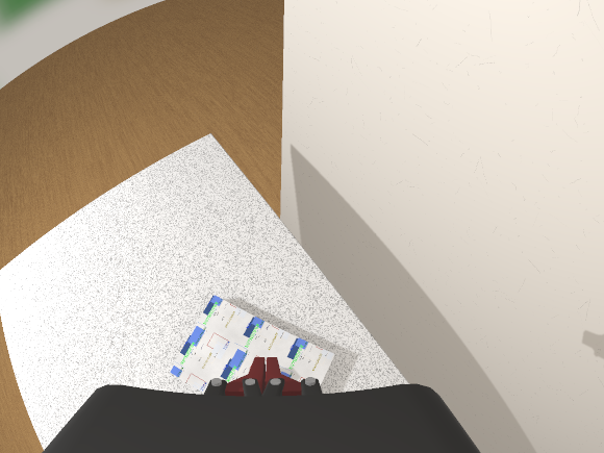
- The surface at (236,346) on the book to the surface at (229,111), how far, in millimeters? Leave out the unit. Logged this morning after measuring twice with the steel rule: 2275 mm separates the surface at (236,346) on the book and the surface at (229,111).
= 2275
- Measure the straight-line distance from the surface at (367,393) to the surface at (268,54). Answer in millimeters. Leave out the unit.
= 3457
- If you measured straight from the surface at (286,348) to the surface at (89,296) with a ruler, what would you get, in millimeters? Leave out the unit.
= 533
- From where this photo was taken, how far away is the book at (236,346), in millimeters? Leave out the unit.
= 574
